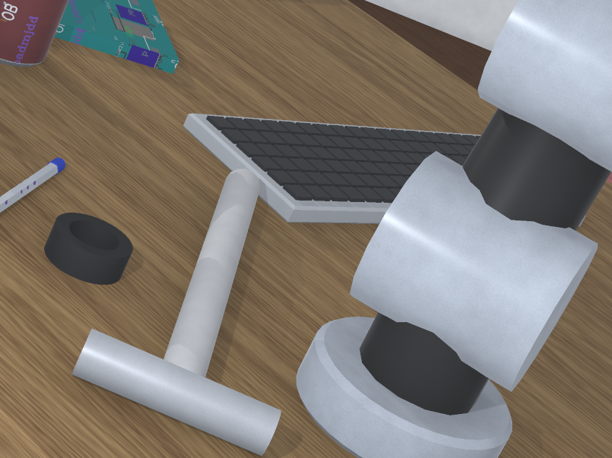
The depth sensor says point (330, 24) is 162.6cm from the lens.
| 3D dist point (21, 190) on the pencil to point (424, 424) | 28cm |
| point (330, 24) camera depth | 162.6cm |
